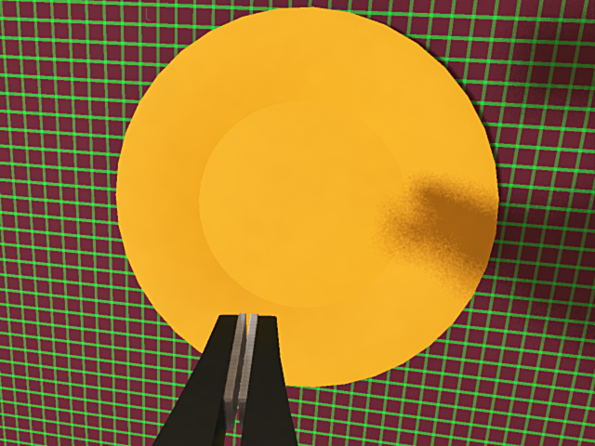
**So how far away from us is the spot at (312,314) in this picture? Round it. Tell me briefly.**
Approximately 0.28 meters.

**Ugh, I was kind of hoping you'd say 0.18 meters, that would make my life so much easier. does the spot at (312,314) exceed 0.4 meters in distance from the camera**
Nope

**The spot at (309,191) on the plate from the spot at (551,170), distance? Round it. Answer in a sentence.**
It's about 0.13 meters.

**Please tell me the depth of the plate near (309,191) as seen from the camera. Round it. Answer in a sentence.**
It's 0.27 meters away.

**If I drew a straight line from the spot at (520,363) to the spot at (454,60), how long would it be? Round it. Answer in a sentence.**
I'd say 0.18 meters.

